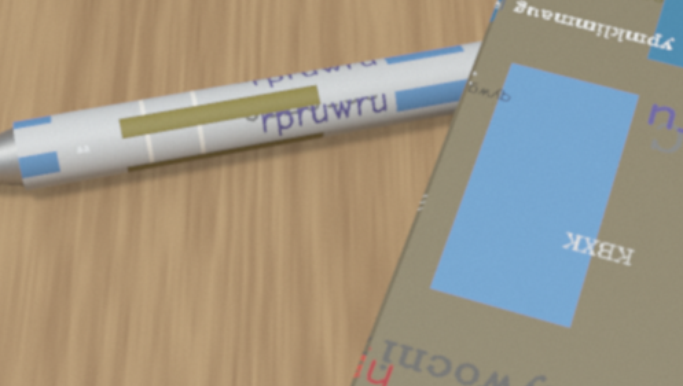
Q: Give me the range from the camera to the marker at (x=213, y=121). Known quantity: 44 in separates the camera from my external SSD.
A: About 12.6 in
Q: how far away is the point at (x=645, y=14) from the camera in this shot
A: About 10.8 in
